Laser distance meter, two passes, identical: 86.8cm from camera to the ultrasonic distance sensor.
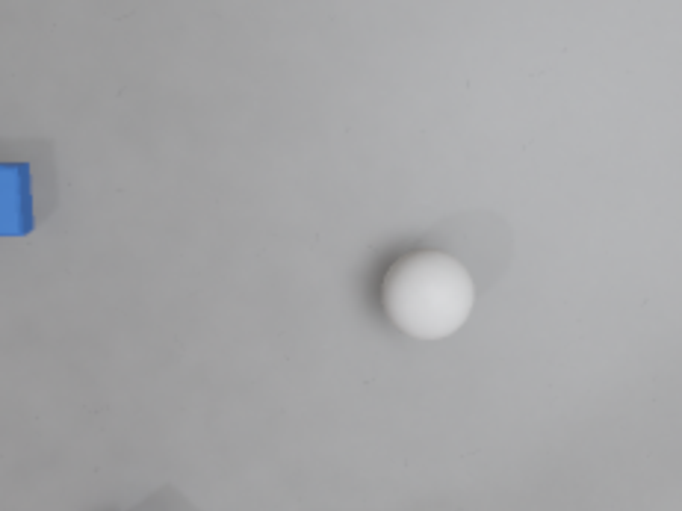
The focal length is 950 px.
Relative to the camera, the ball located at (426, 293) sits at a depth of 38.5cm.
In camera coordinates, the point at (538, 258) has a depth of 42.2cm.
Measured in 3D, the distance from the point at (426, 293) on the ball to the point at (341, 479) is 11.2cm.
